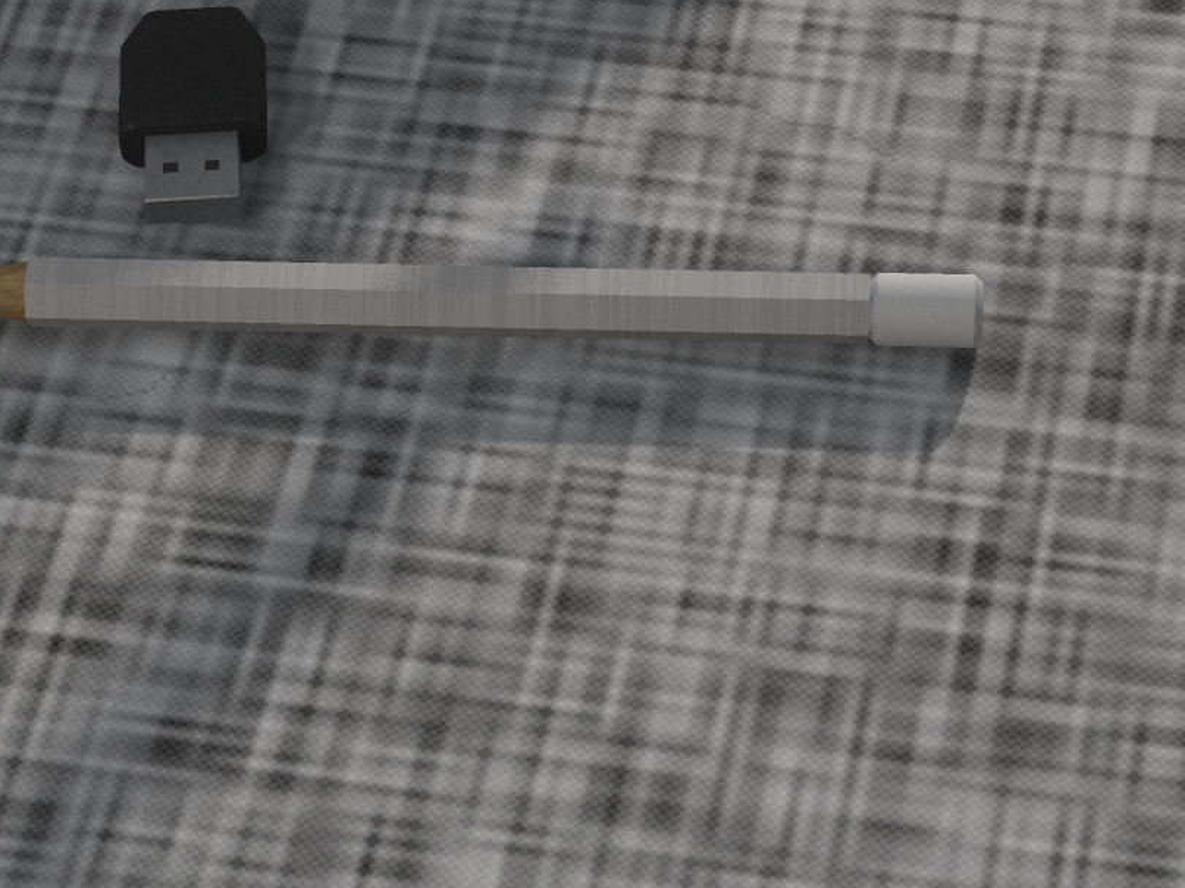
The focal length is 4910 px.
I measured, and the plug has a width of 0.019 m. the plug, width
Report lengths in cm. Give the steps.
True span ≈ 1.9 cm (given)
Answer: 1.9 cm
